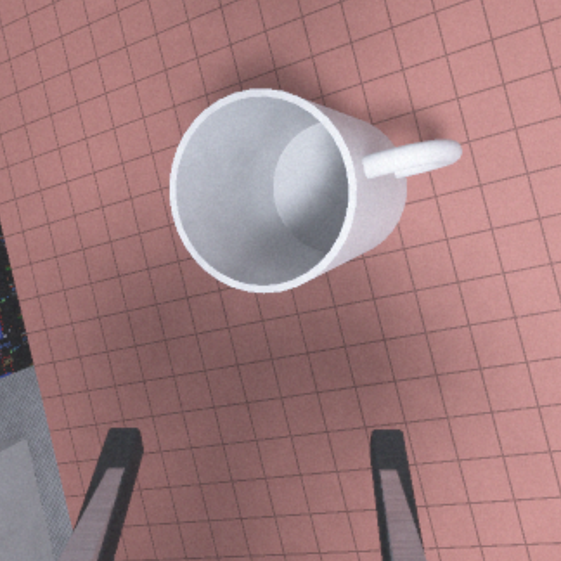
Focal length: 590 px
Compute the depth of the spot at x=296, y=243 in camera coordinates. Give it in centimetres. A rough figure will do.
34 cm or so.
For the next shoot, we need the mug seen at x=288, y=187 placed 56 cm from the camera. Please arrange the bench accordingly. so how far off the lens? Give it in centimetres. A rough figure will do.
I'd say 35 cm.
